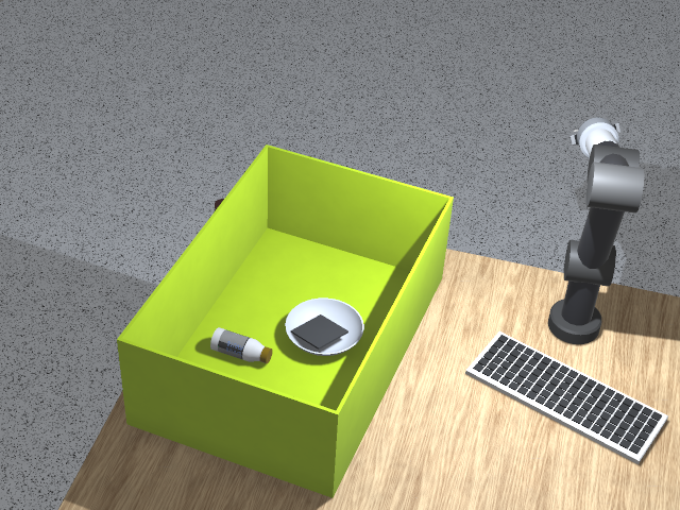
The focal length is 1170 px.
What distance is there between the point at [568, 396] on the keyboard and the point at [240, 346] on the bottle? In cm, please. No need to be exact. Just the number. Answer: 62
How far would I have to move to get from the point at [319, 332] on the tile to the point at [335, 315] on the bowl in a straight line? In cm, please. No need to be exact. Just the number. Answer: 7
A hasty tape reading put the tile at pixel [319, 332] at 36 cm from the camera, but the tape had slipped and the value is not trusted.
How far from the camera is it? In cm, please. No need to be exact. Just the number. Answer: 226
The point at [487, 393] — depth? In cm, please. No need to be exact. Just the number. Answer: 220
